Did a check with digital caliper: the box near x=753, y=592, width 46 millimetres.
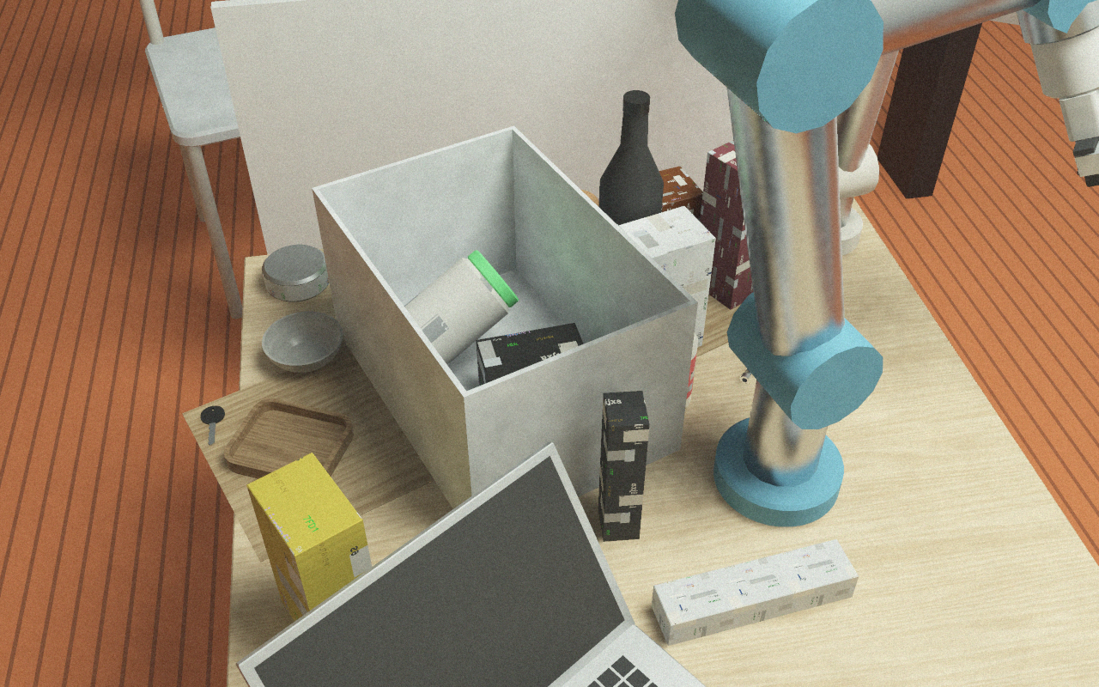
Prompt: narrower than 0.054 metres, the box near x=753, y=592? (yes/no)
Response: yes

